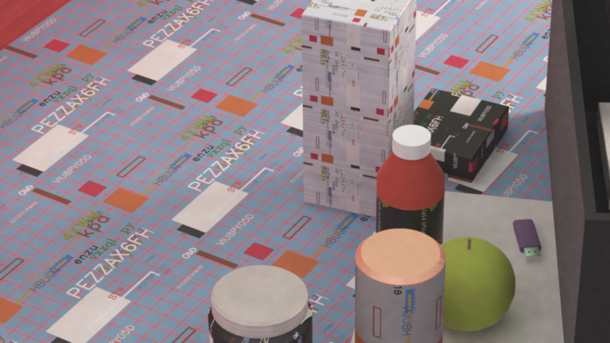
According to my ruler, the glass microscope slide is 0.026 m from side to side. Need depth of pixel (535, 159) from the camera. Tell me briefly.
Seen from the camera, pixel (535, 159) lies at a depth of 1.75 m.
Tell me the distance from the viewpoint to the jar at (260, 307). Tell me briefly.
The camera sees the jar at (260, 307) at a depth of 1.42 m.
